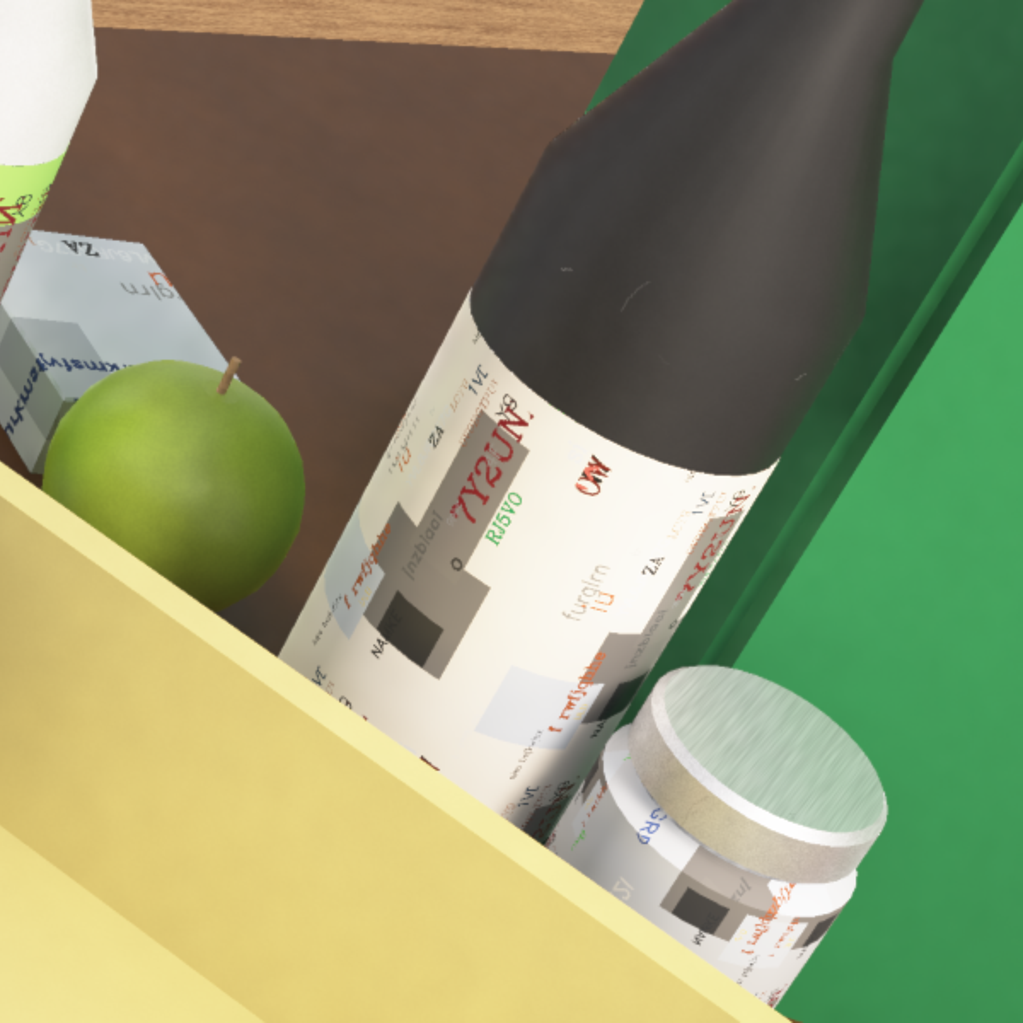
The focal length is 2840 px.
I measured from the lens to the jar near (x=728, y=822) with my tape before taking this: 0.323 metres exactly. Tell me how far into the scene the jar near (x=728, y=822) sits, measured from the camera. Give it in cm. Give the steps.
Depth ≈ 32.3 cm (your figure)
So the depth is 32.3 cm.
